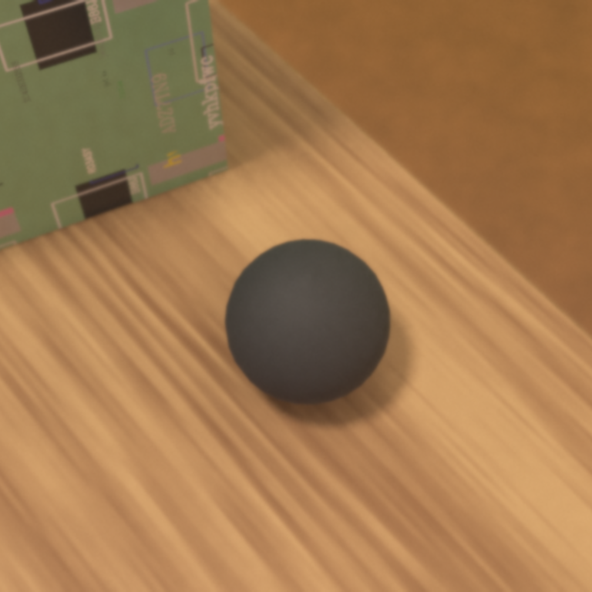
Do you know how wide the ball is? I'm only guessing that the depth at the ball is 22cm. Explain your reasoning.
Distance ~ 30.5 cm
Endpoints: (224, 321), (390, 321)
Apparent size = 390 - 224 = 166 px
Focal length ~ 1180 px
True size = distance * apparent size / focal length = 30.5 * 166 / 1180 = 4.3 cm
